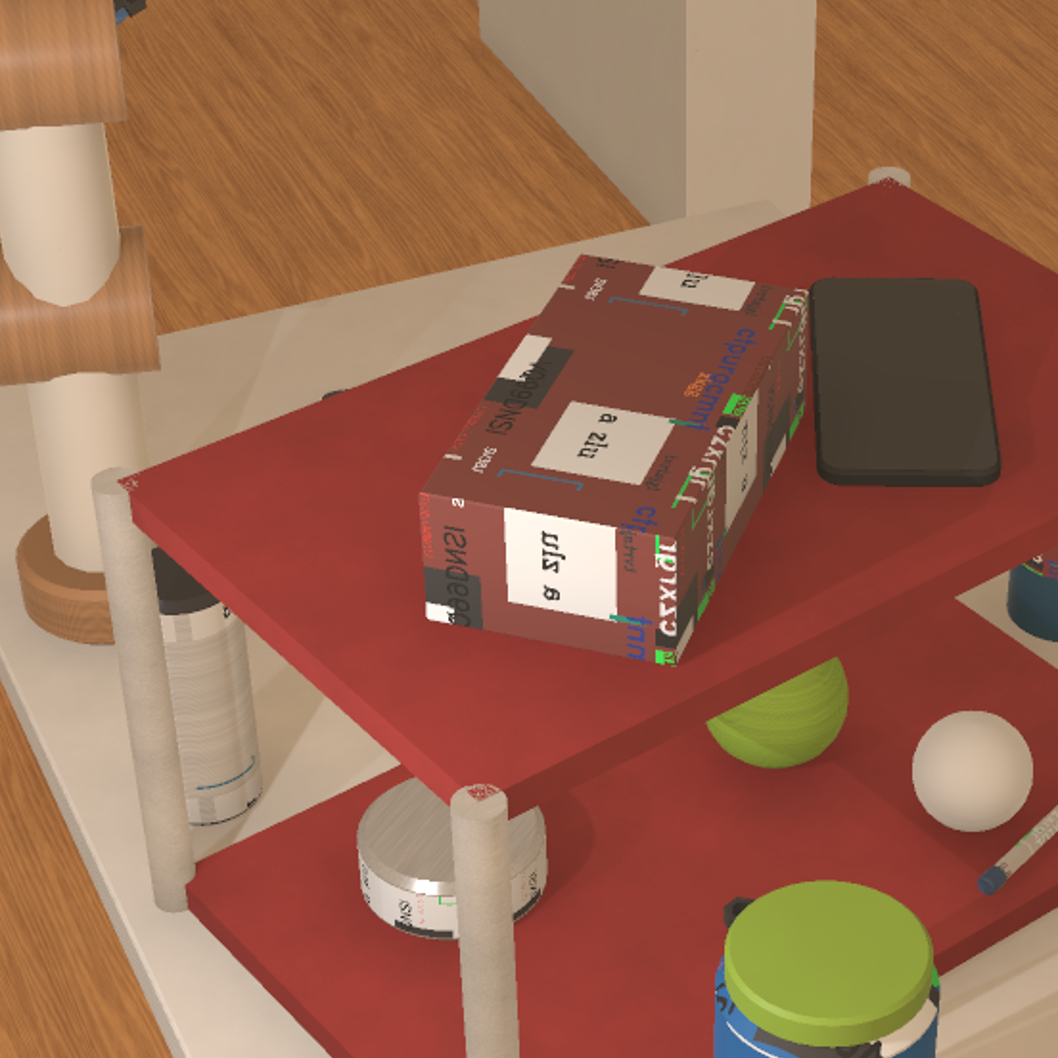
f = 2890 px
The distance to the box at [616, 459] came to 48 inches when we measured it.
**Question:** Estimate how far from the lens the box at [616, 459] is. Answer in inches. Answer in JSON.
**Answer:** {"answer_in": 48}

